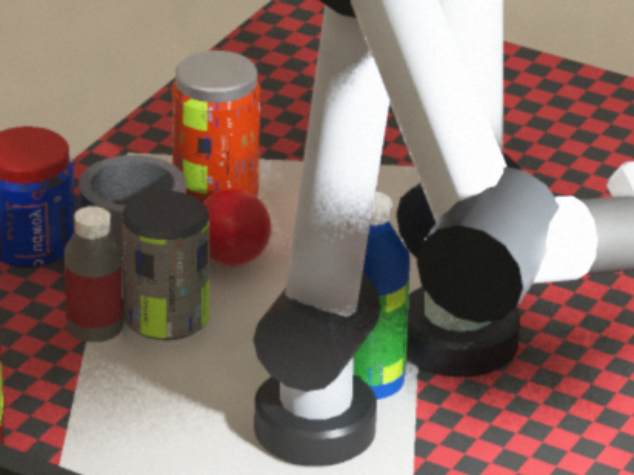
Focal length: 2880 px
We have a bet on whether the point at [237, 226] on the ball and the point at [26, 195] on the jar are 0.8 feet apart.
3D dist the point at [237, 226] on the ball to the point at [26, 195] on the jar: 0.6 feet
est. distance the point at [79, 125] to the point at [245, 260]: 6.1 feet
